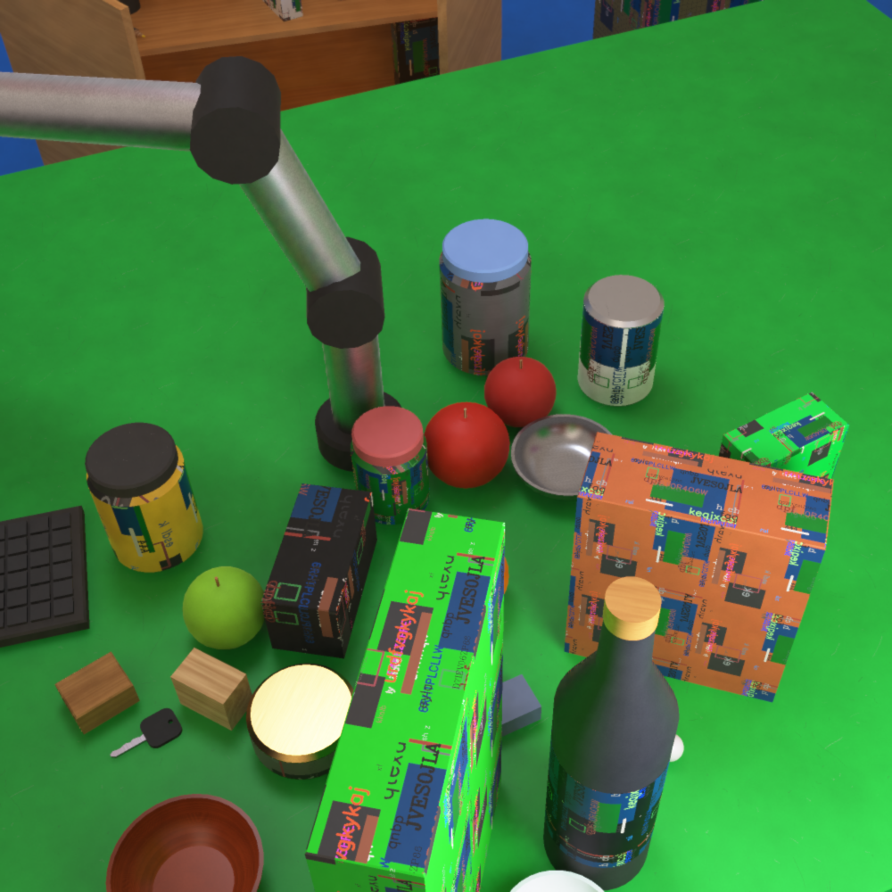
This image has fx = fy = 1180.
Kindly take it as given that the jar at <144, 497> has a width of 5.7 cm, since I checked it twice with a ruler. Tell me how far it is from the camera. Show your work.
Physical size ≈ 5.7 cm, as given
Edges: (98, 510), (190, 483)
Size in pixels = √((190 − 98)² + (510 − 483)²) = 96 px
Depth = focal length × physical size ÷ size in pixels = 1180 × 5.7 ÷ 96 = 70.1 cm
